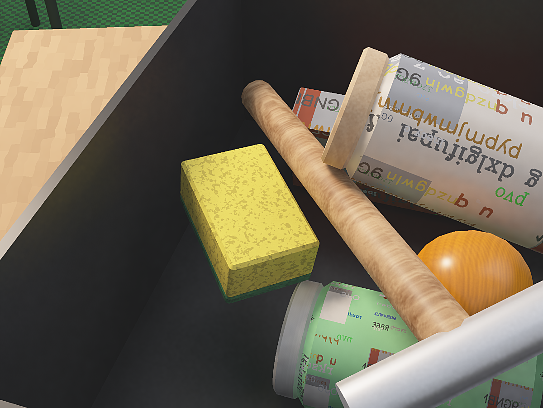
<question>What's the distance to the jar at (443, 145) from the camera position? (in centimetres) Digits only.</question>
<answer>36</answer>
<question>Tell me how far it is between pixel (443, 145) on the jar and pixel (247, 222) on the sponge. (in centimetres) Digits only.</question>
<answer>11.9</answer>
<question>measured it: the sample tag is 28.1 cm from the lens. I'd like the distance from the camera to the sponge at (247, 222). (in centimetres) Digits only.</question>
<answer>40.3</answer>
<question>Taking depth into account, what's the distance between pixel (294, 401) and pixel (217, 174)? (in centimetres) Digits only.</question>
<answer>15.2</answer>
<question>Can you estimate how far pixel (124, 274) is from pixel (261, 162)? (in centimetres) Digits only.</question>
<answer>11.4</answer>
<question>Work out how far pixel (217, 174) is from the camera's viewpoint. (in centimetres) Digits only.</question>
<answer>42.5</answer>
